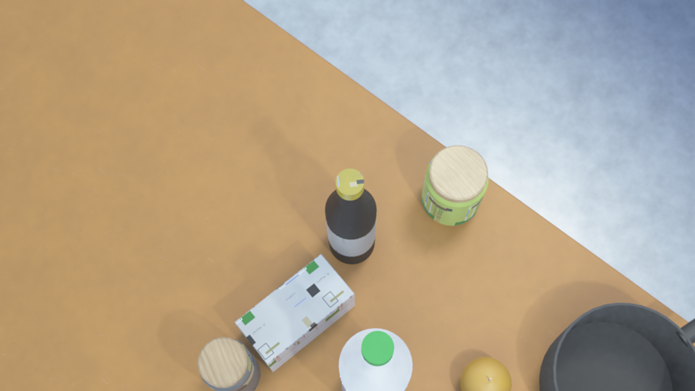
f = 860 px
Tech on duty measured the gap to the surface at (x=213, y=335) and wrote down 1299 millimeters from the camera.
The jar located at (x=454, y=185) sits 1242 millimeters from the camera.
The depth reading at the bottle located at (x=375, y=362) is 926 millimeters.
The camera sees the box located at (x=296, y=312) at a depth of 1223 millimeters.
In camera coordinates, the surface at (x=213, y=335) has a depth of 1299 millimeters.
